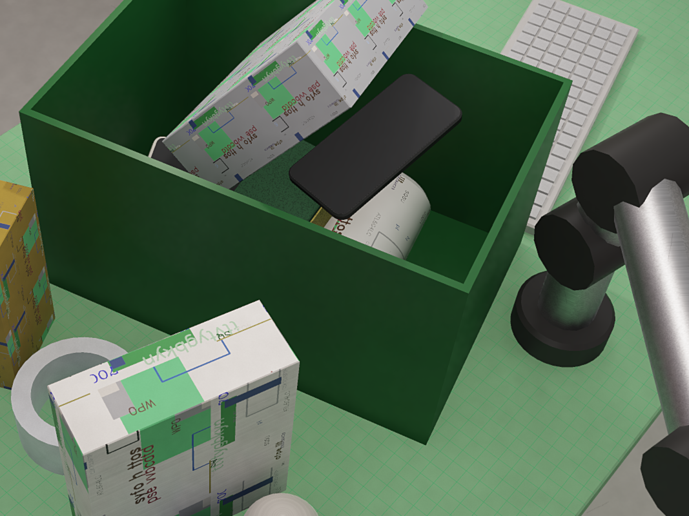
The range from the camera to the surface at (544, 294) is 1076 mm.
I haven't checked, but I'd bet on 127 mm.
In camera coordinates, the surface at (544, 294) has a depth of 1076 mm.
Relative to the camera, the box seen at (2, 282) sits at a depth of 931 mm.
